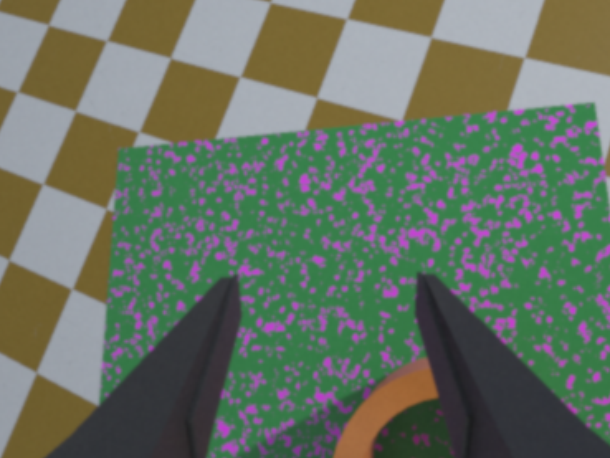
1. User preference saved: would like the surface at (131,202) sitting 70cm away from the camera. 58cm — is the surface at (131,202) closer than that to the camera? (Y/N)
Y
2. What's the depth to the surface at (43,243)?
~30.8cm
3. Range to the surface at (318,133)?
~27.1cm
